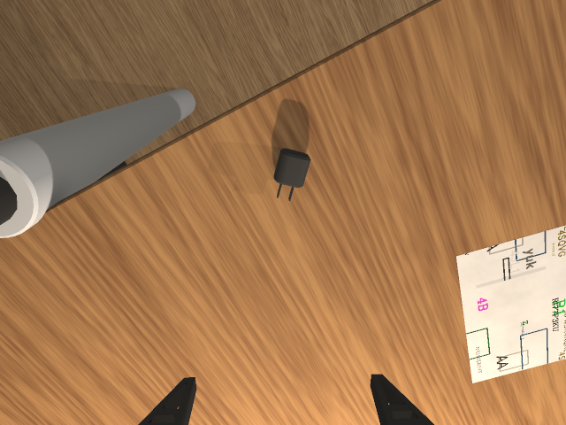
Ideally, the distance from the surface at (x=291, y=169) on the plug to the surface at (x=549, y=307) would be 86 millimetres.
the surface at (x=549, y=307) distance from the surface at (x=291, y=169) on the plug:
387 millimetres.
